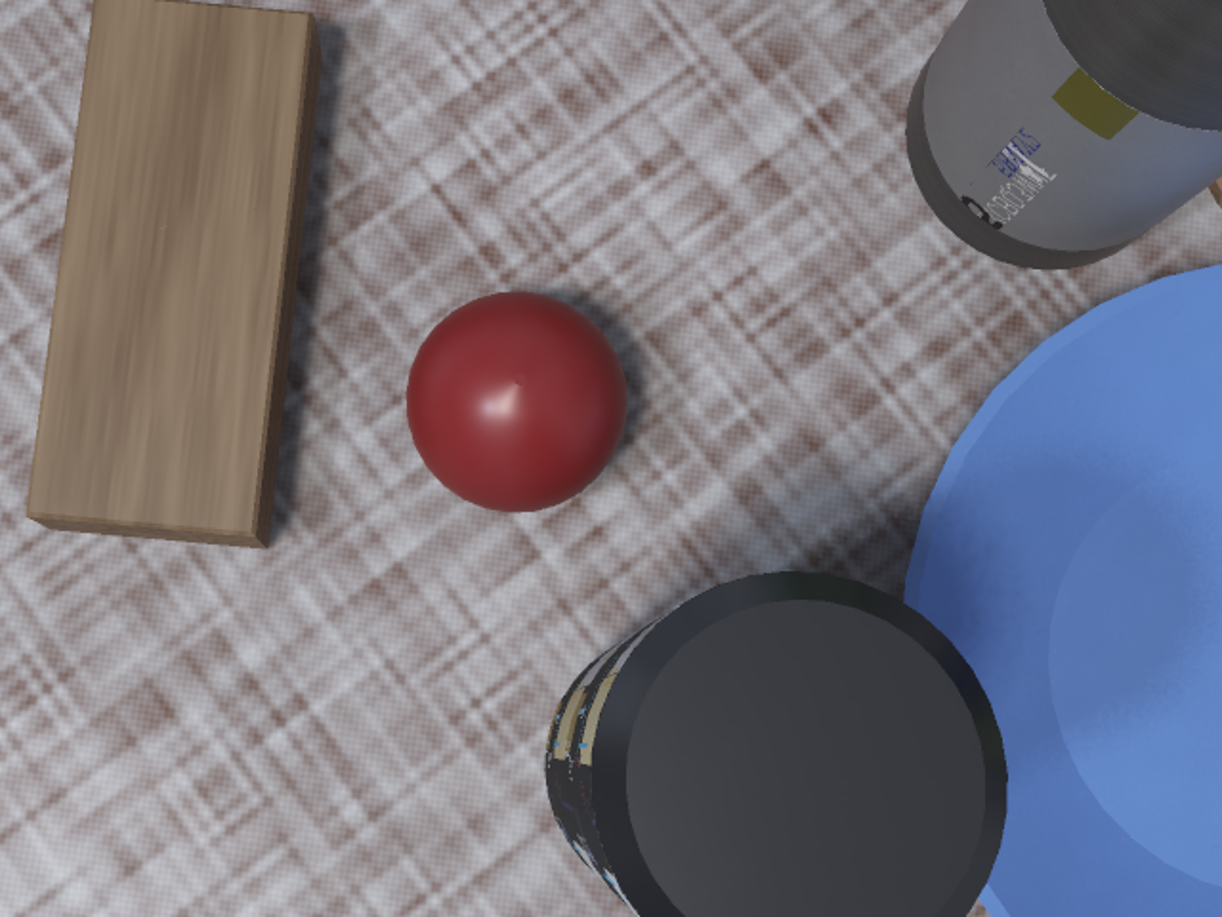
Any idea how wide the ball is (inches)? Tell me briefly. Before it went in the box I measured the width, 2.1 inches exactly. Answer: 2.1 inches
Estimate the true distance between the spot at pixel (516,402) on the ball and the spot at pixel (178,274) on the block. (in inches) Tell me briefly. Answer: Straight line: 3.8 inches.
